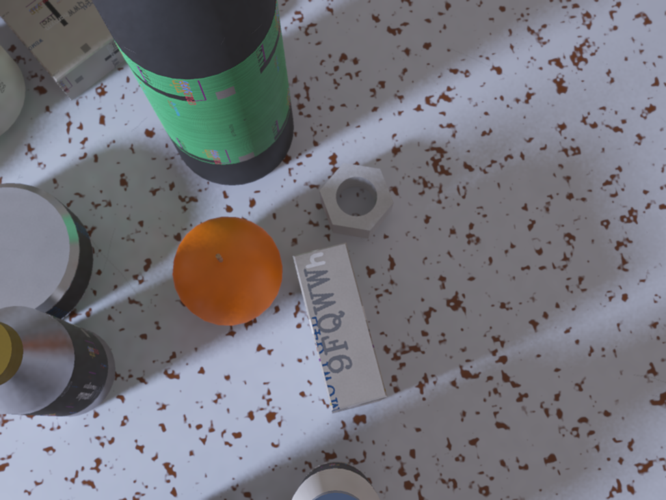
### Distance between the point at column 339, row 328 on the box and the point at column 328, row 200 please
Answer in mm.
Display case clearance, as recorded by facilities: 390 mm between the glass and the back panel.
About 96 mm, straight-line.

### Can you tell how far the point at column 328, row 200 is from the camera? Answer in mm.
Approximately 458 mm.

